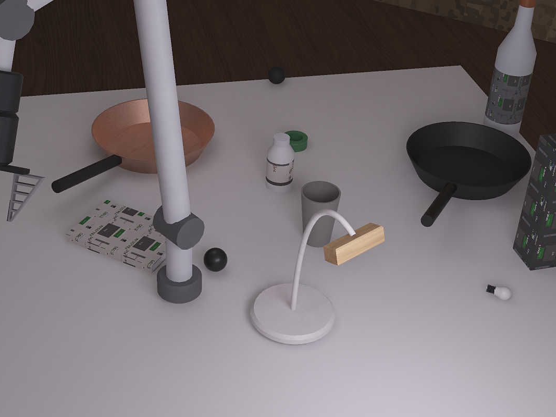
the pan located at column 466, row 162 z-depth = 1.87 metres
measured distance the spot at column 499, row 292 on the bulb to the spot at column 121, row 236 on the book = 0.63 metres
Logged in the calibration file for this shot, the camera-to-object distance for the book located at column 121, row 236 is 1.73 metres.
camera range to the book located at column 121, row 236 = 1.73 metres
